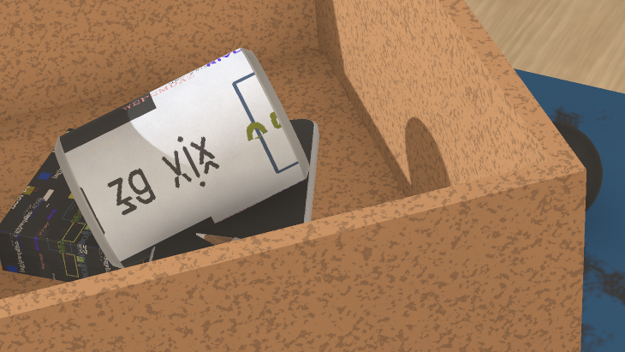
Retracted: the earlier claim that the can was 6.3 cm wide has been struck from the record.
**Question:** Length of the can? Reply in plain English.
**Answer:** 10.9 cm, roughly.

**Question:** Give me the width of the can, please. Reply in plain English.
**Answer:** It measures about 7.3 cm.

